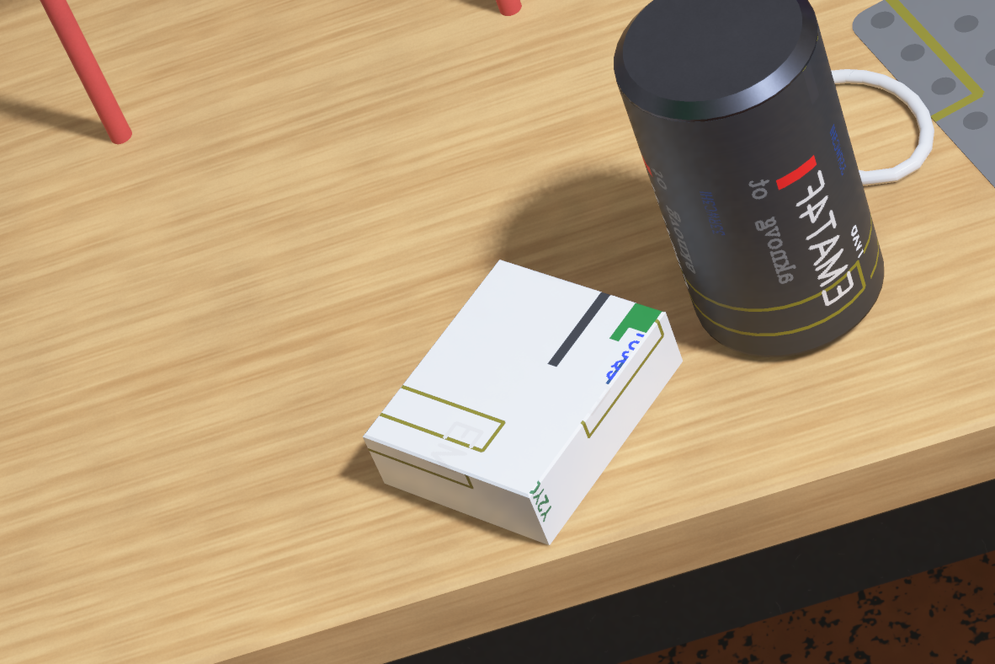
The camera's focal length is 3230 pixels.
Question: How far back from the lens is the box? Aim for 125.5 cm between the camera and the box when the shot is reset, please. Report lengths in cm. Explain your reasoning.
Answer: Actual size ≈ 7.4 cm
Endpoints: (440, 336), (610, 460)
Apparent size = sqrt((610 - 440)^2 + (460 - 336)^2) = 210 px
Depth = focal length * actual size / apparent size = 3230 * 7.4 / 210 = 113.8 cm
